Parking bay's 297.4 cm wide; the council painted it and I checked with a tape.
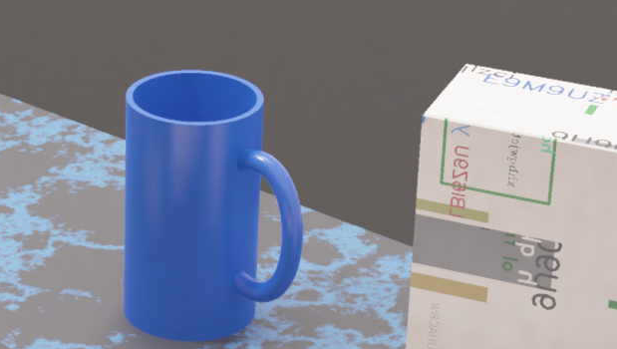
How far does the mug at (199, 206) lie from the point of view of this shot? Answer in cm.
113.7 cm

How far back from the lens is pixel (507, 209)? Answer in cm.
96.2 cm

